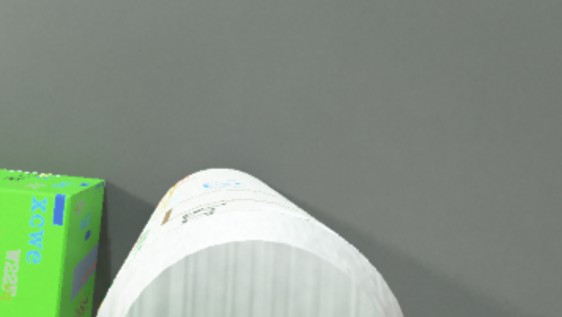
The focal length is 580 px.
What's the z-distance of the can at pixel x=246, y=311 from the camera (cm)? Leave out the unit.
9.2

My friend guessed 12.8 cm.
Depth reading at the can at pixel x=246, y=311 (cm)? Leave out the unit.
9.2

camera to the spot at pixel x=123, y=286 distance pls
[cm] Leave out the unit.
9.1

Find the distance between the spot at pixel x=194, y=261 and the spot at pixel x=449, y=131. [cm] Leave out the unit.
16.7

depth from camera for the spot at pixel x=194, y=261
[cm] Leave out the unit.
9

